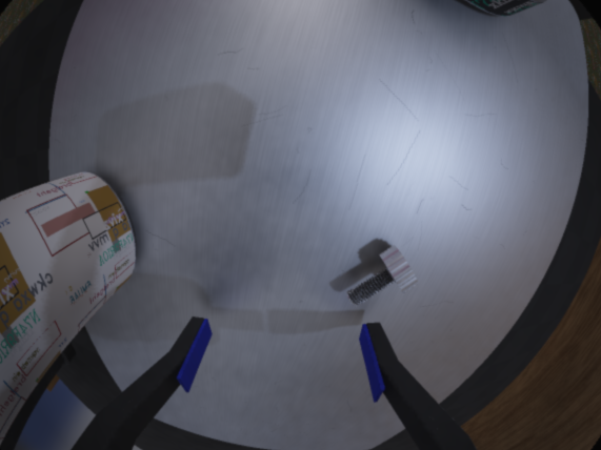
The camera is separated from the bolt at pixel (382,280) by 0.086 metres.
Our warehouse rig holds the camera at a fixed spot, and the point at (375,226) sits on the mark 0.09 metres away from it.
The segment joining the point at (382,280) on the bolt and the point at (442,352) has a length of 0.105 metres.
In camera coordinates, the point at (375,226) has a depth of 0.09 metres.
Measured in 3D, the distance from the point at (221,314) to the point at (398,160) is 0.11 metres.
